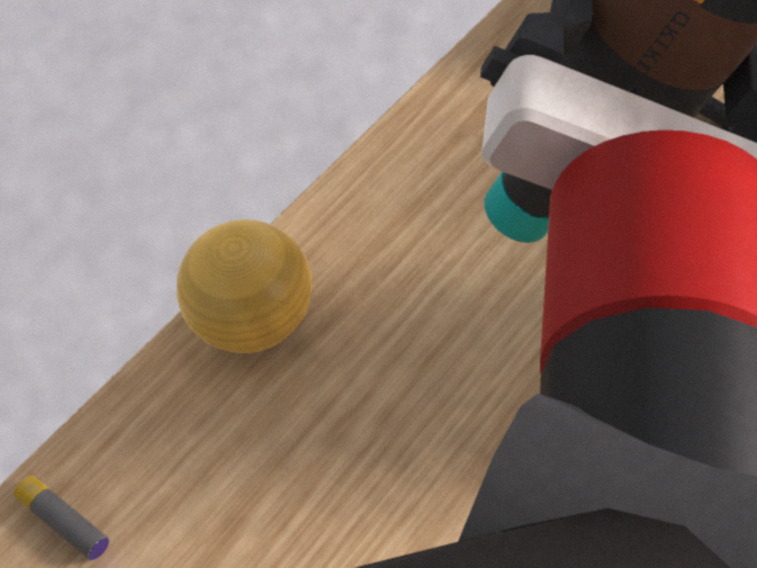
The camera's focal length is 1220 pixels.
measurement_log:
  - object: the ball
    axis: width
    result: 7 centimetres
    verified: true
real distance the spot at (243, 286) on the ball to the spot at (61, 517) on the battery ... 14.4 centimetres
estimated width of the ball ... 7 centimetres
